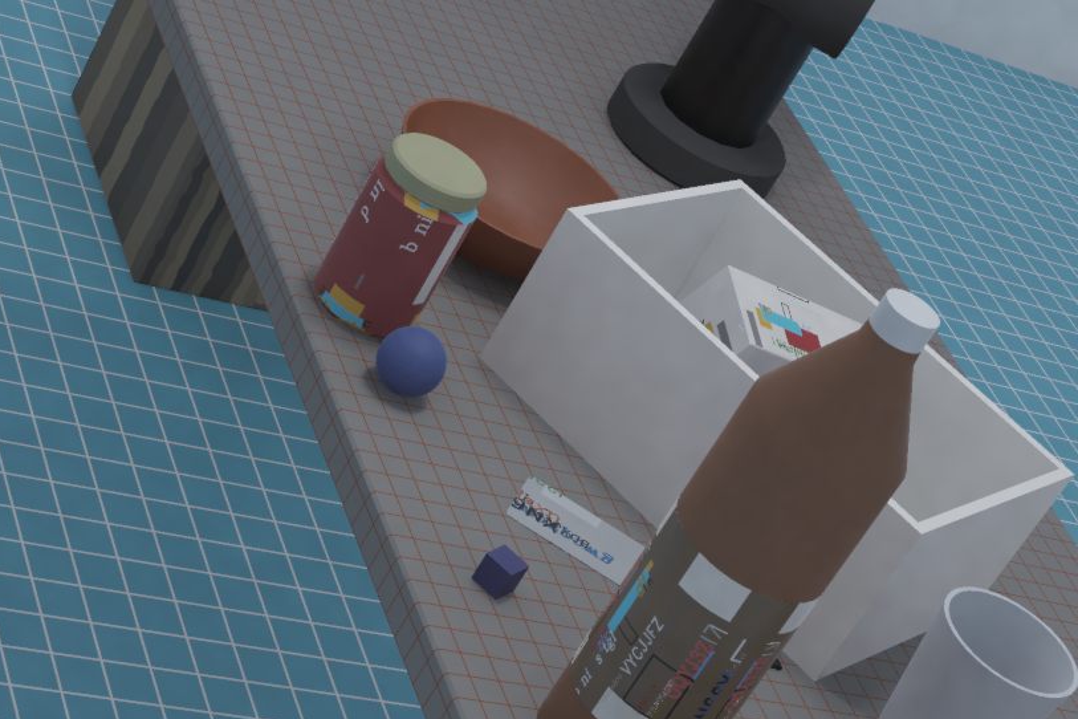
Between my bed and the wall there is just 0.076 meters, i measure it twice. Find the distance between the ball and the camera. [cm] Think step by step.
Actual size ≈ 4.2 cm
Edge pixels: (386, 386), (436, 336)
Apparent size = √((436 - 386)² + (386 - 336)²) = 71 px
Focal length ≈ 2830 px
Distance from the camera = focal length × actual size / apparent size = 2830 × 4.2 / 71 = 167.4 cm
